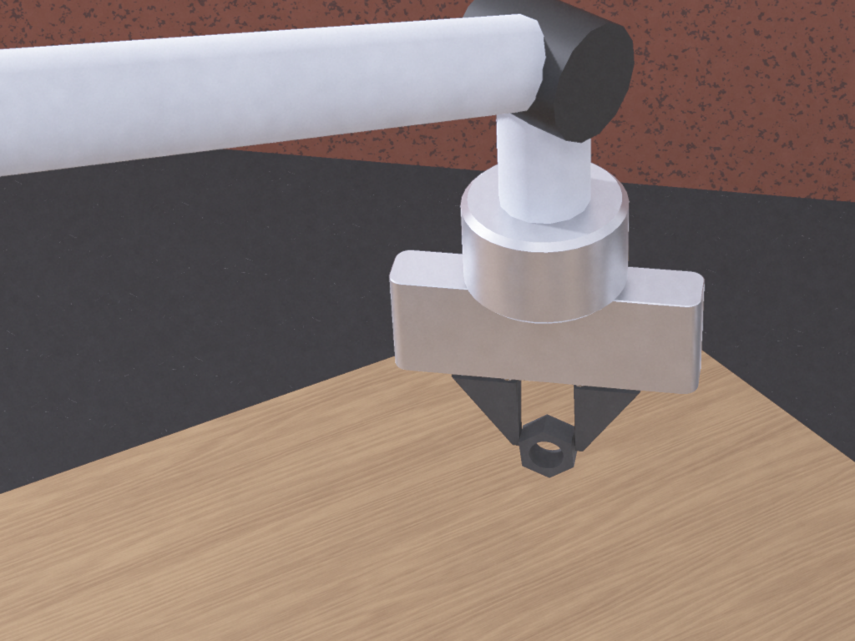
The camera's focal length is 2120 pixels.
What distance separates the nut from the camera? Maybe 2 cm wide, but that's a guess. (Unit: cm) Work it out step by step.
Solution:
Real size ≈ 2.7 cm
Endpoints: (520, 448), (574, 443)
Size in the image = √((574 − 520)² + (448 − 443)²) = 54 px
Depth = focal length × real size ÷ size in the image = 2120 × 2.7 ÷ 54 = 106.0 cm
